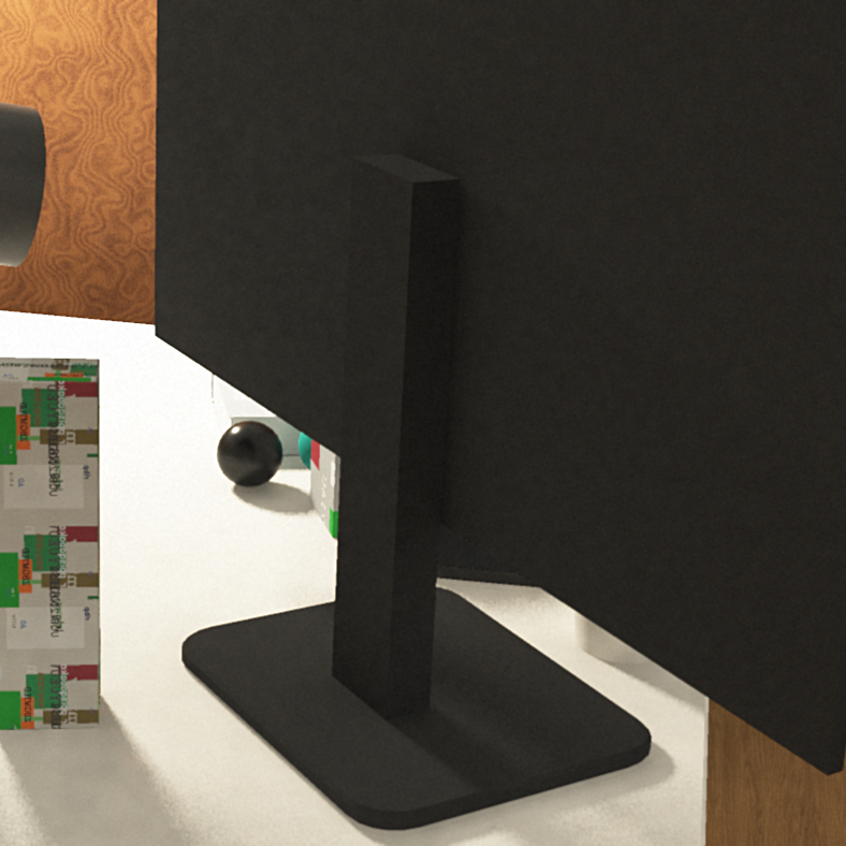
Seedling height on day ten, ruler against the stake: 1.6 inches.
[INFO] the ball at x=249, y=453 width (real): 1.6 inches
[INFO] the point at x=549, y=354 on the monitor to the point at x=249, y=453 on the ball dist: 17.5 inches
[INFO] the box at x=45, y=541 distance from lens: 37.3 inches
